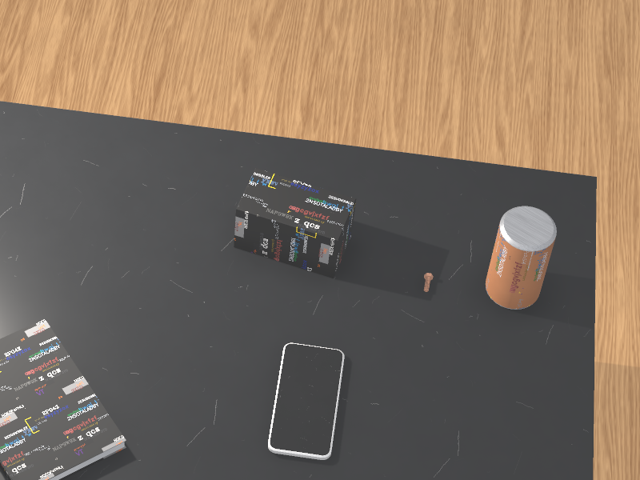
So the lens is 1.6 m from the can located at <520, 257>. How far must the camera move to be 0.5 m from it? 1.1 m
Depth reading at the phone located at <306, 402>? 1.58 m
